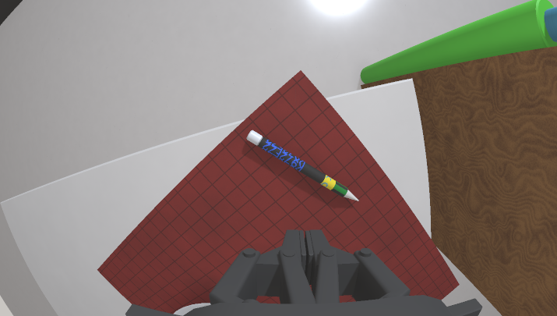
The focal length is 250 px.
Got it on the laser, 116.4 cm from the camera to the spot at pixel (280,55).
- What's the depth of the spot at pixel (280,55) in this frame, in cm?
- 116.4 cm
